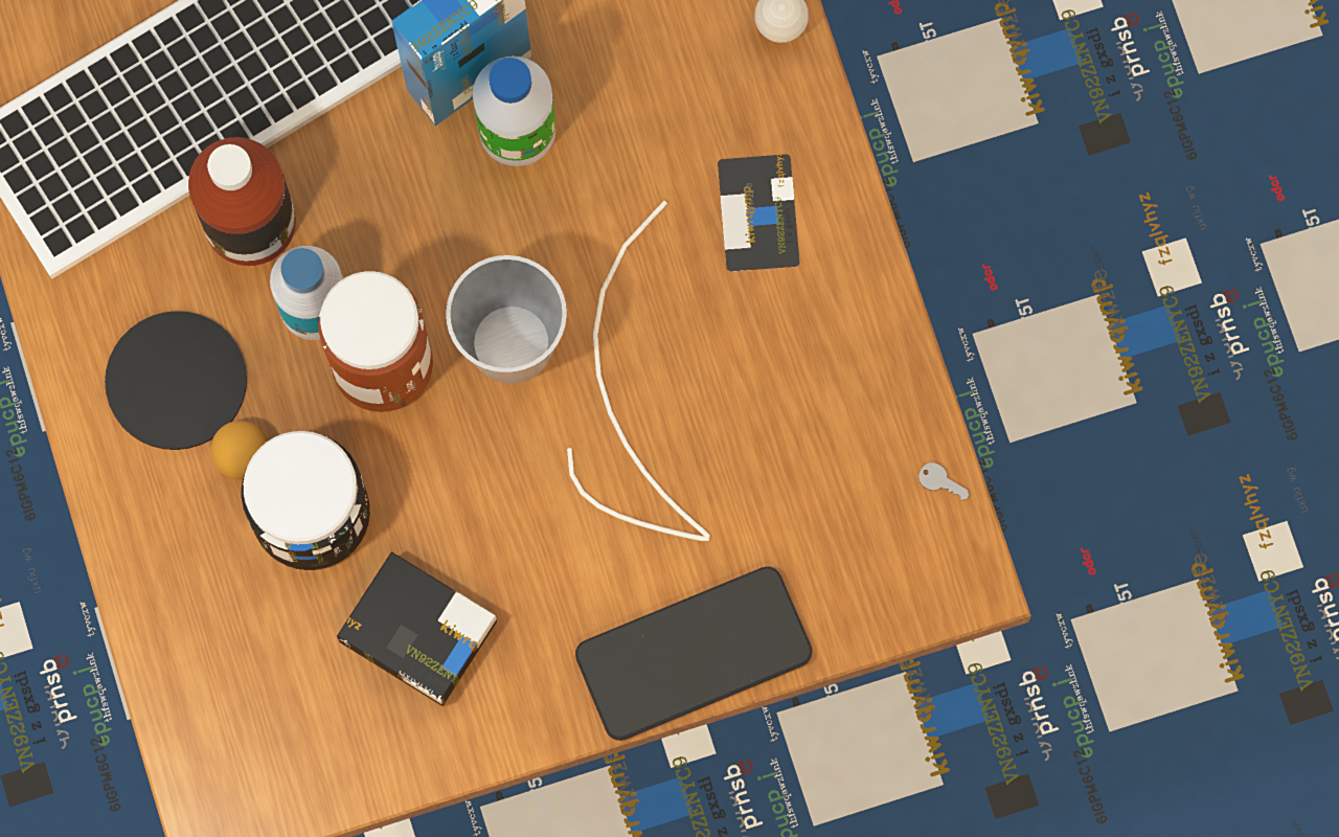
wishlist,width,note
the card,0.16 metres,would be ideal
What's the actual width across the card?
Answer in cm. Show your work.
Distance from the camera ≈ 327.1 cm
Edges: (722, 216), (795, 209)
Span in the image = sqrt((795 - 722)^2 + (216 - 209)^2) = 73 px
Focal length ≈ 4440 px
Actual span = distance from the camera * span in the image / focal length = 327.1 * 73 / 4440 = 5.4 cm
